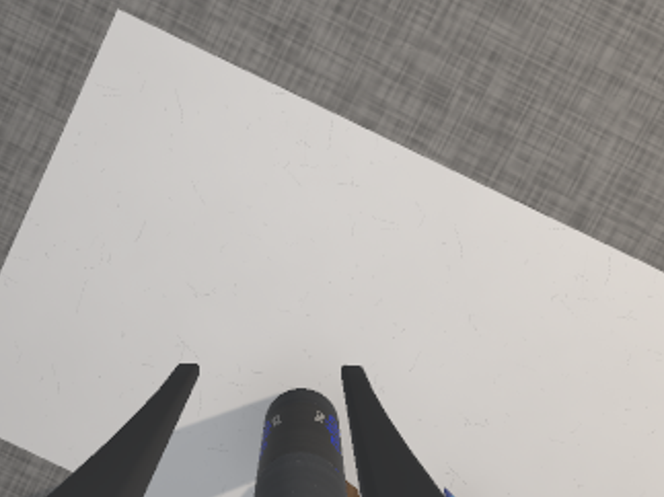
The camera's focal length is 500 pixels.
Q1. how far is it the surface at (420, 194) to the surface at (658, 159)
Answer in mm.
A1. roughly 135 millimetres

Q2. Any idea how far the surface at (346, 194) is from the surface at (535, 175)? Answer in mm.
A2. roughly 107 millimetres

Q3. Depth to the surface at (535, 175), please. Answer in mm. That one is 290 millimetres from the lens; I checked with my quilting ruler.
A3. 290 millimetres

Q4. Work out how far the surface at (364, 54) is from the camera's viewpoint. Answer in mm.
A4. roughly 268 millimetres

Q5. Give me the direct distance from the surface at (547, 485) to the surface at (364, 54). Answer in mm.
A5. roughly 275 millimetres

